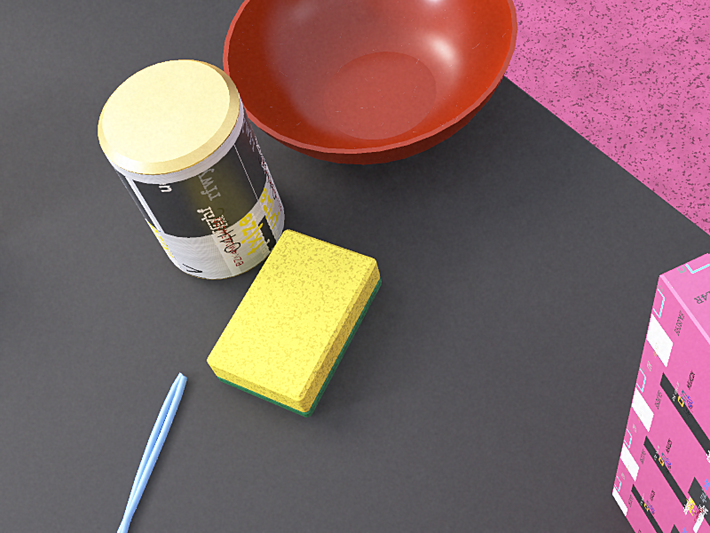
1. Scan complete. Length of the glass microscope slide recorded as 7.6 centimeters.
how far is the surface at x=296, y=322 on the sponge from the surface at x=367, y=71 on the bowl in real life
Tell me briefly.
Looks like 19.4 centimeters.
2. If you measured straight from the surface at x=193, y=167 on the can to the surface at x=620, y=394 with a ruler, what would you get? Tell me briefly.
The distance is about 24 centimeters.
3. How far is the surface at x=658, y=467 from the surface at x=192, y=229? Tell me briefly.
Estimated: 26.4 centimeters.
